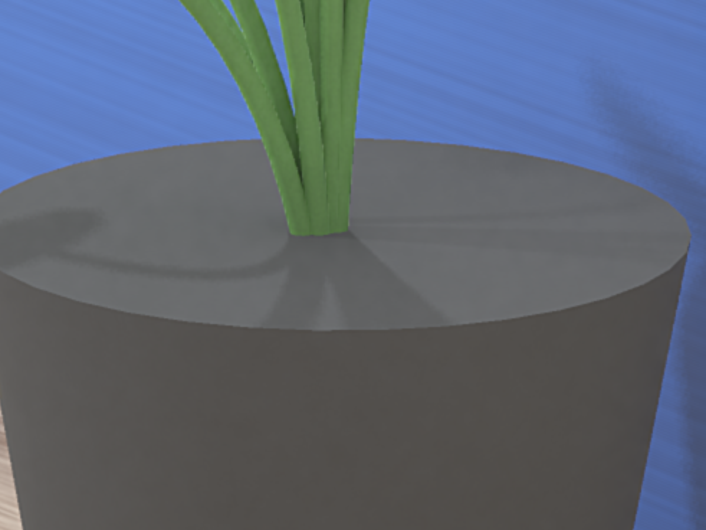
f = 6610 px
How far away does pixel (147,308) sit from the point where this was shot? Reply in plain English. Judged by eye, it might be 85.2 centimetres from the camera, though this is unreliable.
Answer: The range from the camera to pixel (147,308) is 107.8 centimetres.
